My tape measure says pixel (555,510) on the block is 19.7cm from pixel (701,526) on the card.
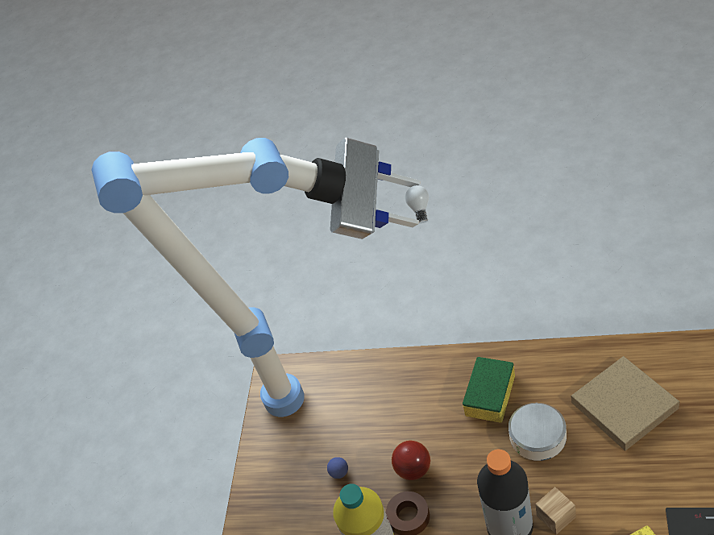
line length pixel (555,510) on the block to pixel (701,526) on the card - 19.7cm
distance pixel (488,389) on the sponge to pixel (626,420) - 20.9cm
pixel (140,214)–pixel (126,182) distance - 6cm
